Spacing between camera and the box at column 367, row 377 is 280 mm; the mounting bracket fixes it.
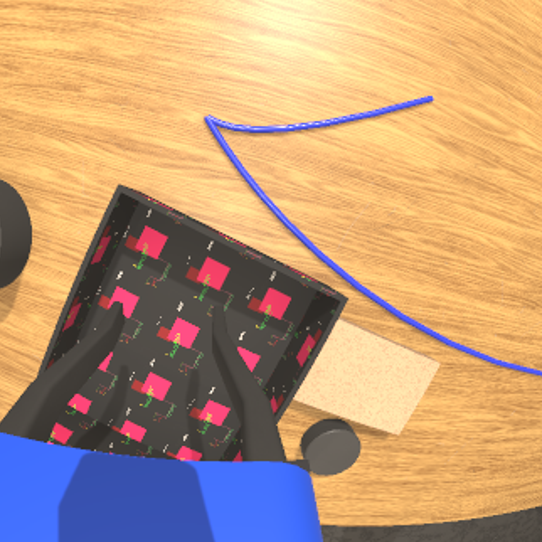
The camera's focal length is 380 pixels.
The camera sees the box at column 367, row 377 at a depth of 280 mm.
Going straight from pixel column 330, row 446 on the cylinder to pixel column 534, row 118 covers 355 mm.
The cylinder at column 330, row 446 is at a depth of 283 mm.
